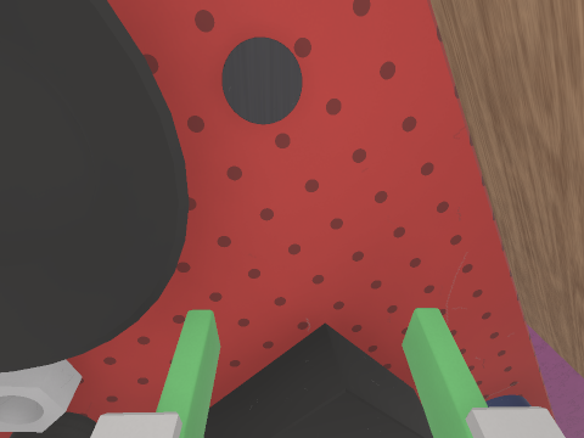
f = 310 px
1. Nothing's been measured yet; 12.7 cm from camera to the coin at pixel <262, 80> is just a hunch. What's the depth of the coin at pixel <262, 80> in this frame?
roughly 9.8 cm
